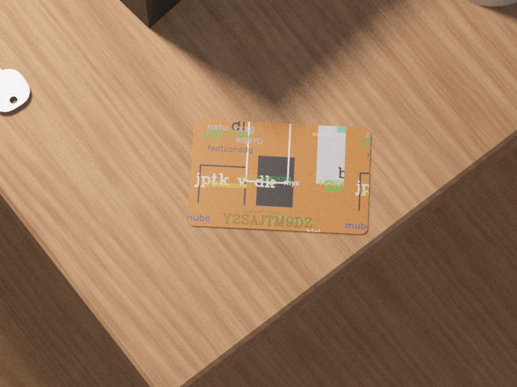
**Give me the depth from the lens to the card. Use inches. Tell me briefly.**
Maybe 34.4 inches.

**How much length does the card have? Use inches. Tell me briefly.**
About 3.4 inches.

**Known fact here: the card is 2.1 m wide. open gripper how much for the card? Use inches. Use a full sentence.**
It looks closer to 2.1 inches, so I'd double-check that 2.1 m.

